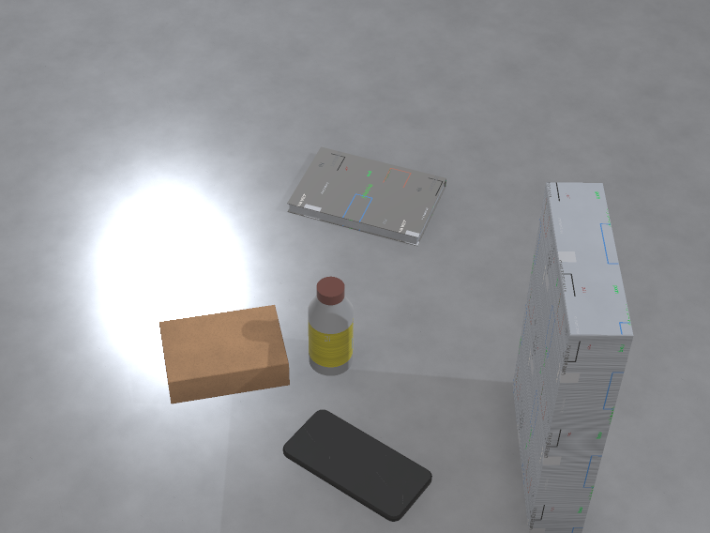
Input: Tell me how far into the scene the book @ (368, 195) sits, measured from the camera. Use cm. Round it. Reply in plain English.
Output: 158 centimeters or so.
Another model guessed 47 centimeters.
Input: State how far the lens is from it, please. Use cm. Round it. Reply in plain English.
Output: Maybe 158 centimeters.
